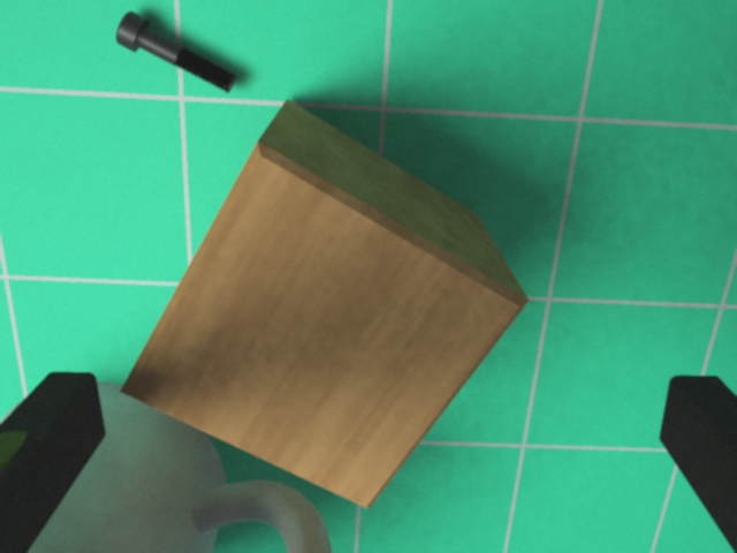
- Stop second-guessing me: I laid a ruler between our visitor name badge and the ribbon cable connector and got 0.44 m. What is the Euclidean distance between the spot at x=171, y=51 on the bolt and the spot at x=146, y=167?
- 0.03 m
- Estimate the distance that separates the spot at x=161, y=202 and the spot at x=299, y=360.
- 0.068 m
